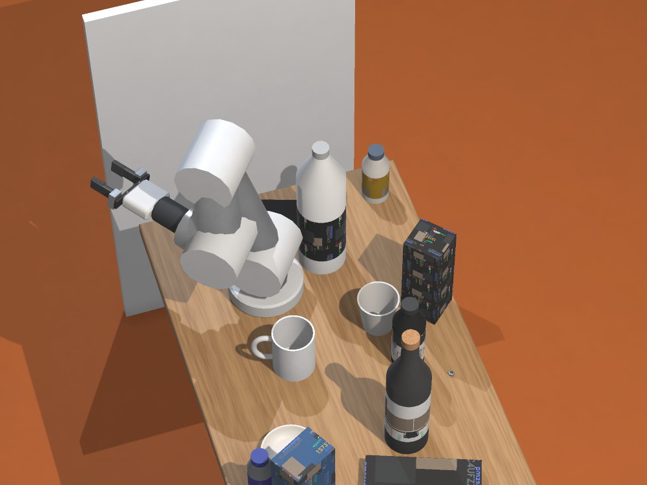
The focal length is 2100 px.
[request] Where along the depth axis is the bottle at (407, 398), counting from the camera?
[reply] 3.47 meters
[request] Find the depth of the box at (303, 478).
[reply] 3.4 meters
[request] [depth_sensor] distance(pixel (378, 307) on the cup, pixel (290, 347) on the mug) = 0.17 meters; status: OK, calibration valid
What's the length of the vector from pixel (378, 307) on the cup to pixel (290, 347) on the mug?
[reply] 0.17 meters
